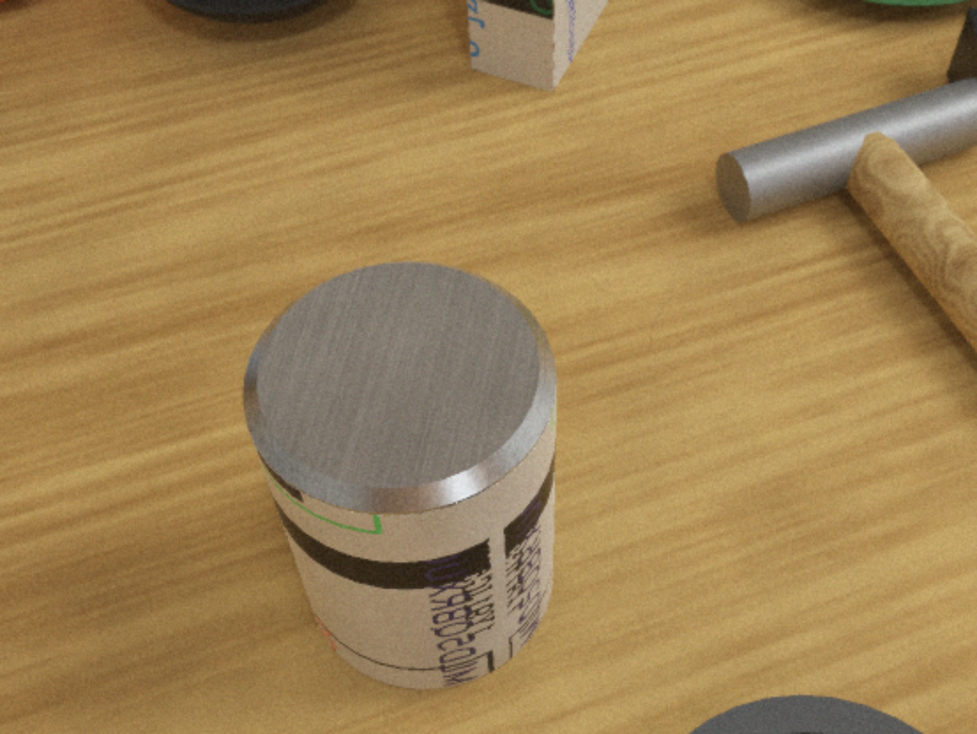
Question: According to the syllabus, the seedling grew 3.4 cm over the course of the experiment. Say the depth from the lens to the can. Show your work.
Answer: Real span ≈ 7.0 cm
Edges: (265, 475), (553, 475)
Apparent span = 553 − 265 = 288 px
Focal length ≈ 1200 px
Distance from the camera = focal length × real span / apparent span = 1200 × 7.0 / 288 = 29.2 cm
